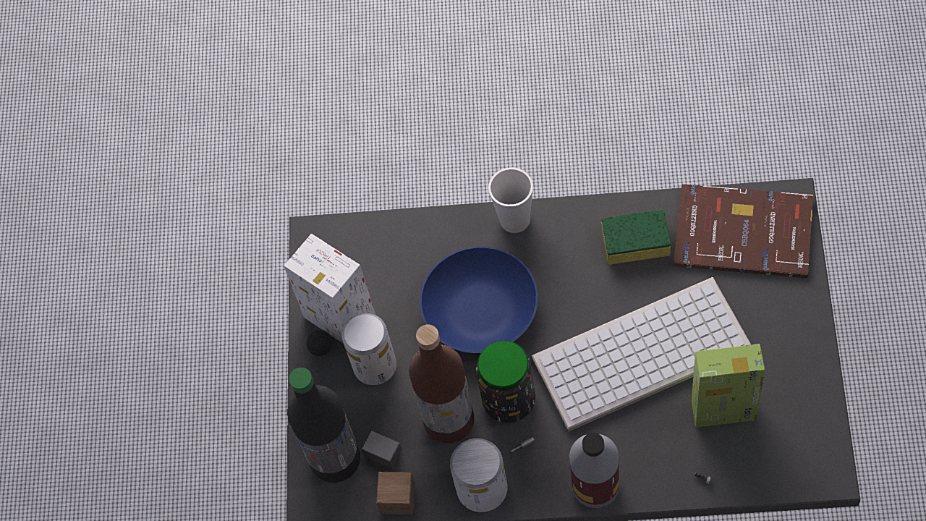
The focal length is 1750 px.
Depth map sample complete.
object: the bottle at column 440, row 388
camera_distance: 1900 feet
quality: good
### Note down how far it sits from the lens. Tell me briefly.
About 7.9 feet, going by the photo. Is 1900 feet a typo?

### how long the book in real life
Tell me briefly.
About 0.7 feet.

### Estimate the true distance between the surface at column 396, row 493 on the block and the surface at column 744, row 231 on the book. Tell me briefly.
~2.2 feet

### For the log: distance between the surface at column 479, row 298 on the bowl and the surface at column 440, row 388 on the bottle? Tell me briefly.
It comes to 1 foot.

